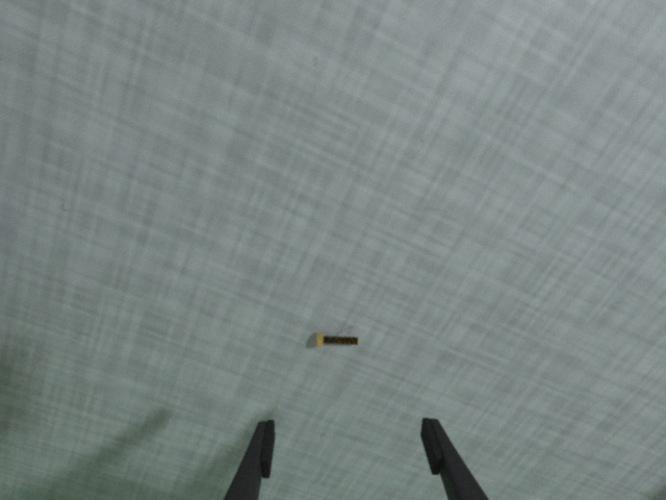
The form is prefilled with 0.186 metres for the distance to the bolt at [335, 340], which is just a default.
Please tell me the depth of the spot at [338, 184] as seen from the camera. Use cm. Approximately 18.6 cm
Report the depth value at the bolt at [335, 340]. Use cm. Approximately 21.2 cm
